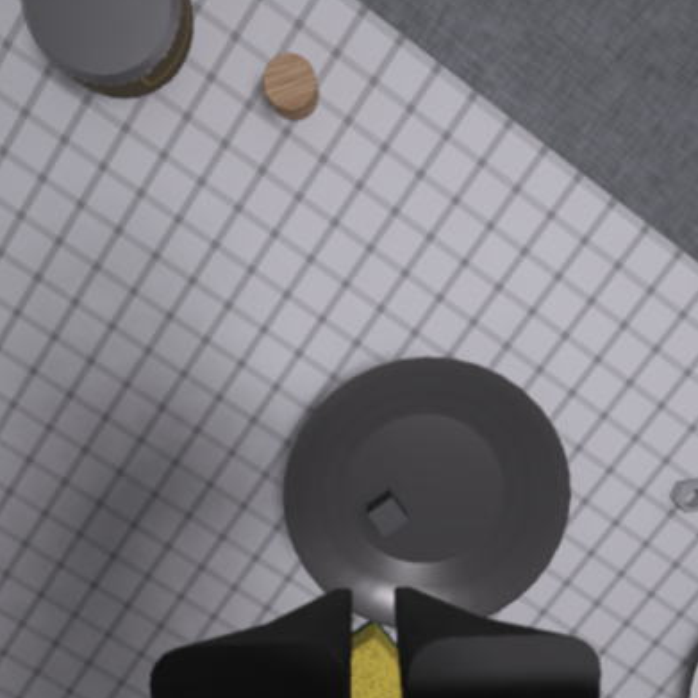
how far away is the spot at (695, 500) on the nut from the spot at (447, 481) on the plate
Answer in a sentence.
The Euclidean distance from the spot at (447, 481) on the plate to the spot at (695, 500) on the nut measures 7 inches.
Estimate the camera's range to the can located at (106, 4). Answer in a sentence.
The can located at (106, 4) sits 14 inches from the camera.
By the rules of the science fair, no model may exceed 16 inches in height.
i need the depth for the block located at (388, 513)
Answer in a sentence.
The z-distance from the camera to the block located at (388, 513) is 16 inches.
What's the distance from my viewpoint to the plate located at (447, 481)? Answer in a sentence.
The distance between the lens and the plate located at (447, 481) is 16 inches.
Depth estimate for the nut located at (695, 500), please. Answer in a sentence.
The range from the camera to the nut located at (695, 500) is 16 inches.
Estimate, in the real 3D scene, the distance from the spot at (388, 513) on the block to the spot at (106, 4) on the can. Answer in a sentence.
The segment joining the spot at (388, 513) on the block and the spot at (106, 4) on the can has a length of 13 inches.
